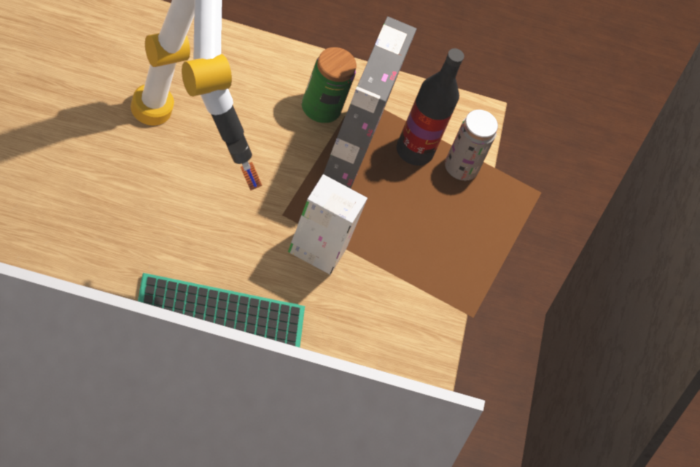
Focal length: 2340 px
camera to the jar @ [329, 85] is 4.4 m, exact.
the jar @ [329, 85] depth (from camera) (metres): 4.4
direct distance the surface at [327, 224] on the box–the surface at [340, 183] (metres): 0.22
